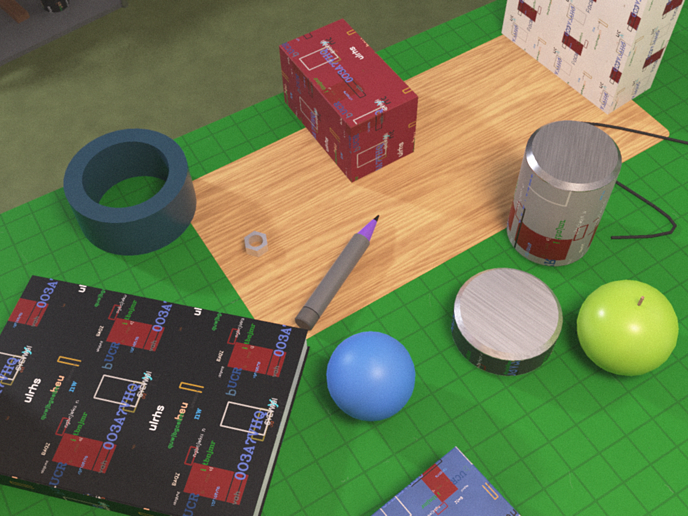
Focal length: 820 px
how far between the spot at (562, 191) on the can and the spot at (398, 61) I get 30.2 centimetres.
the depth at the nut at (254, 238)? About 72.4 centimetres.
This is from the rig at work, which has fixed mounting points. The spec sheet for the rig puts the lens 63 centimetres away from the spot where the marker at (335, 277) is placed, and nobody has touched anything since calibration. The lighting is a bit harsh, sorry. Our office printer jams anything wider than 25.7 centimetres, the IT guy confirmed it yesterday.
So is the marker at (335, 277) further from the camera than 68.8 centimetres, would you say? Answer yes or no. no
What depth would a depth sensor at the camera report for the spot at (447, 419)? 57.9 centimetres.
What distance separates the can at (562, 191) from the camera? That's 57.3 centimetres.
